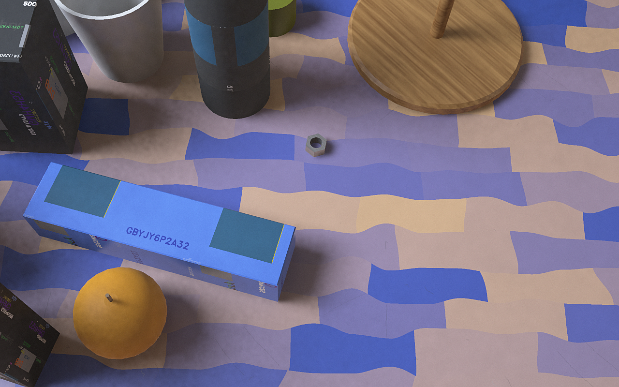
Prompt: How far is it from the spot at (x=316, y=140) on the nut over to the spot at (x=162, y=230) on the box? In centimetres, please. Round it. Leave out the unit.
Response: 15

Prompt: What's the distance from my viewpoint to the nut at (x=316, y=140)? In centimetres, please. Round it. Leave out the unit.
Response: 54

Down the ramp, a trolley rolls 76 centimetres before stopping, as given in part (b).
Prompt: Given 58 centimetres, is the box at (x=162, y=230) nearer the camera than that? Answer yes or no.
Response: Yes.

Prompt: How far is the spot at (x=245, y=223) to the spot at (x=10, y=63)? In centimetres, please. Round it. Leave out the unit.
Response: 19

